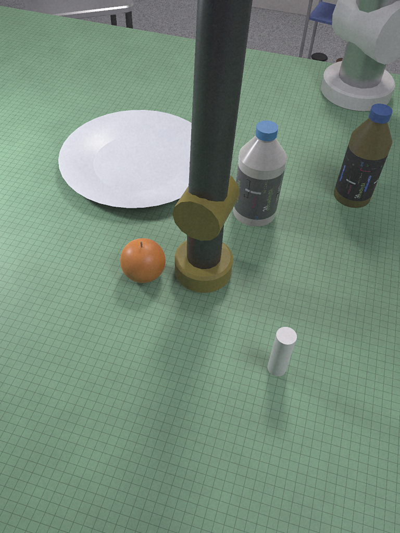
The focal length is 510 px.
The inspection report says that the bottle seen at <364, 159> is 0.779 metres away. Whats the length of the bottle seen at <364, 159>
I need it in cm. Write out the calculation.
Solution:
Depth = 77.9 cm (as stated)
Edges: (346, 205), (384, 104)
Apparent size = √((384 − 346)² + (205 − 104)²) = 108 px
Real size = depth × apparent size / focal length = 77.9 × 108 / 510 = 16.5 cm
